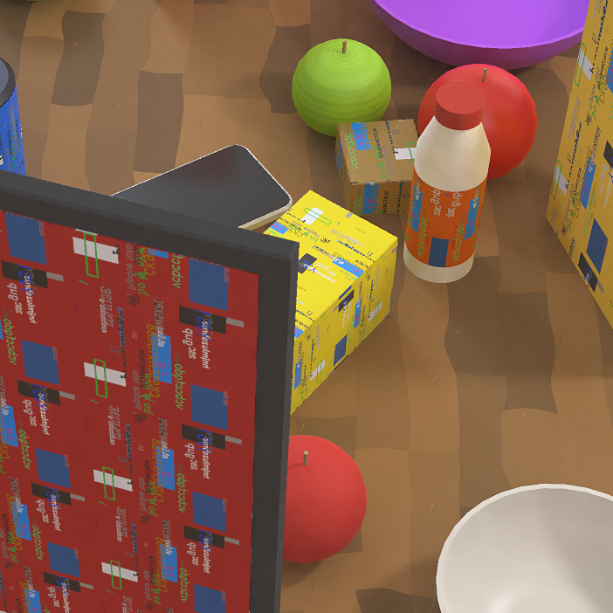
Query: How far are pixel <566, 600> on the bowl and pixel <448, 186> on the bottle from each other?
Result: 262 mm.
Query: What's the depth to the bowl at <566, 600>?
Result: 953 mm.
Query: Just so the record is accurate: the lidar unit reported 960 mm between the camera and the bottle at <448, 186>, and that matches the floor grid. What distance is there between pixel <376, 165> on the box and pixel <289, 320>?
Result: 608 mm.
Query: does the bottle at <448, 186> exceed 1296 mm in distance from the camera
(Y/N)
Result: N.
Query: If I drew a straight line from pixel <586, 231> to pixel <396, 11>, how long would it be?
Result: 249 mm.
